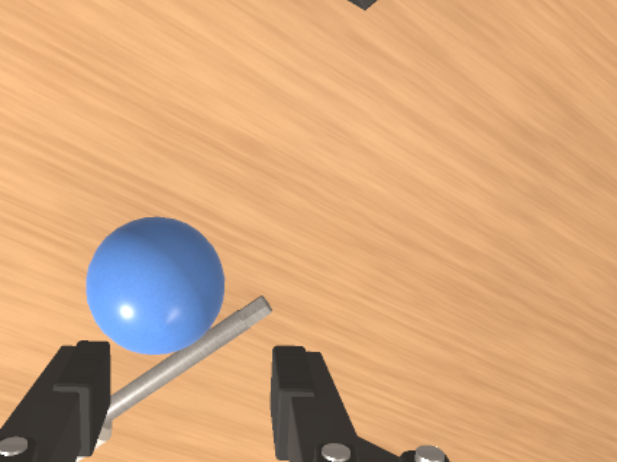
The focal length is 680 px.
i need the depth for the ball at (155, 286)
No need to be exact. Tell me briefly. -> 19 cm.
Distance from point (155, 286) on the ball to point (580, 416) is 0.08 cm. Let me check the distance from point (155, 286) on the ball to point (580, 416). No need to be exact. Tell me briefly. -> About 24 cm, going by the photo. Is 0.08 cm a typo?
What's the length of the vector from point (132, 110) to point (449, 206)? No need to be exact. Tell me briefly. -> About 12 cm, straight-line.
